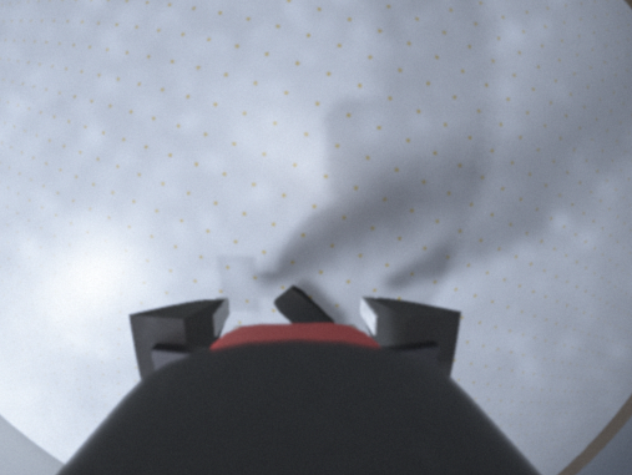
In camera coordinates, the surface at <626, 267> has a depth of 17.9 cm.
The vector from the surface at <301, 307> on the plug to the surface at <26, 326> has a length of 28 cm.
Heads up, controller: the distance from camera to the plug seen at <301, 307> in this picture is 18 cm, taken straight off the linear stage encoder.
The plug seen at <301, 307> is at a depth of 18 cm.
